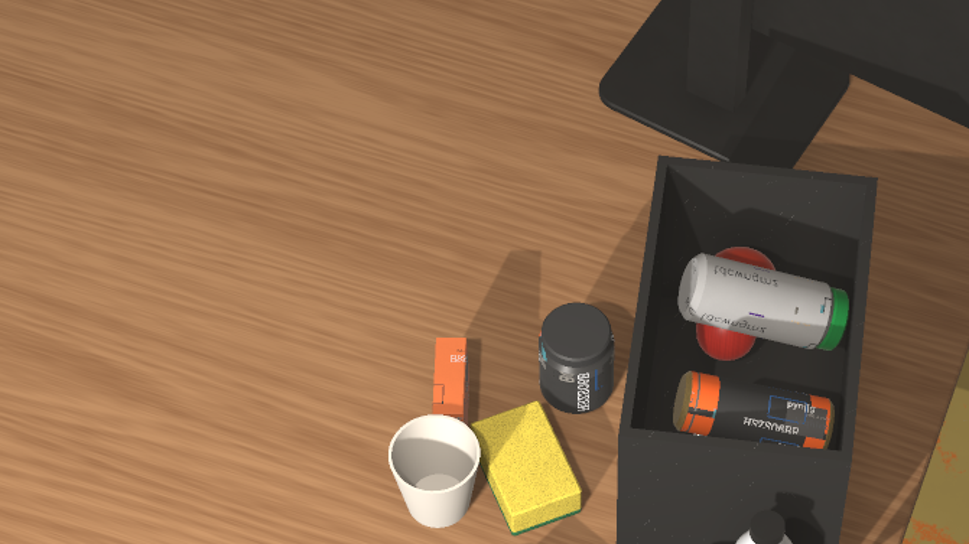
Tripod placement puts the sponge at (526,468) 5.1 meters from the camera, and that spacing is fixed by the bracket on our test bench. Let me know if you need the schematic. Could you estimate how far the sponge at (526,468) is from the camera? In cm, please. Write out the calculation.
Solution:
Distance from the camera ≈ 510.0 cm (your figure)
So the depth is 510.0 cm.
